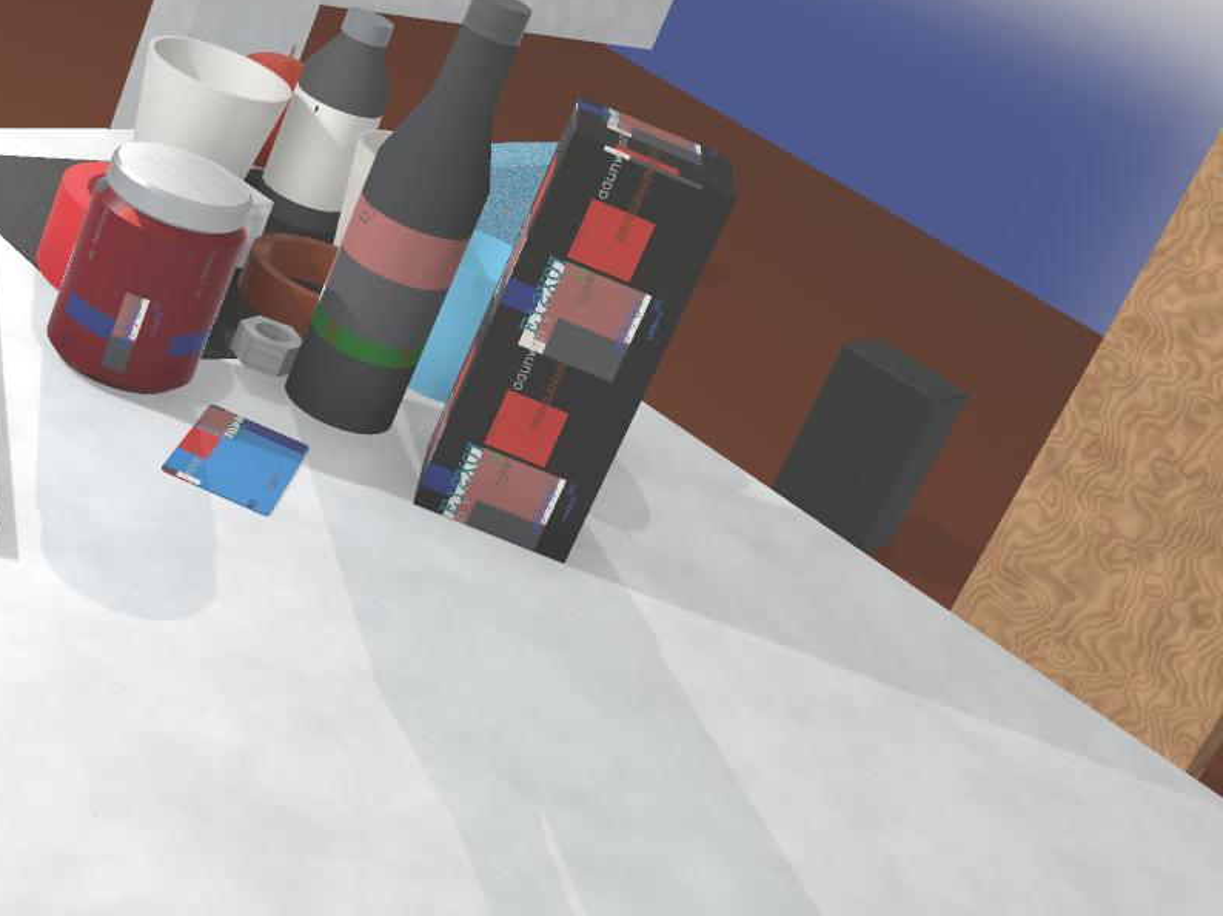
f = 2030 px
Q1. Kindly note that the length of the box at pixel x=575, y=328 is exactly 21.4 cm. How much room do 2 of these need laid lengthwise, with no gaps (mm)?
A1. 428

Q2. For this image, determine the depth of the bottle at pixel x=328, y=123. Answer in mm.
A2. 1251

